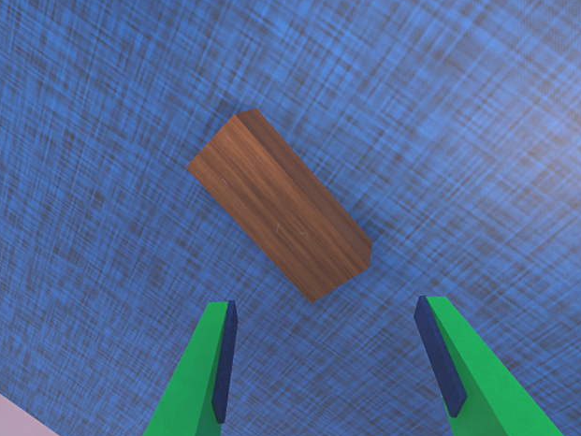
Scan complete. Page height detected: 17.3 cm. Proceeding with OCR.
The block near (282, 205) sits 12.3 cm from the camera.
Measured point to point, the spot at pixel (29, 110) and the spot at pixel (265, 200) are 12.6 cm apart.
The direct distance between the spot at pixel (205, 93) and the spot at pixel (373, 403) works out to 16.3 cm.
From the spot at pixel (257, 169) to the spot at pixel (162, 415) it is 7.6 cm.
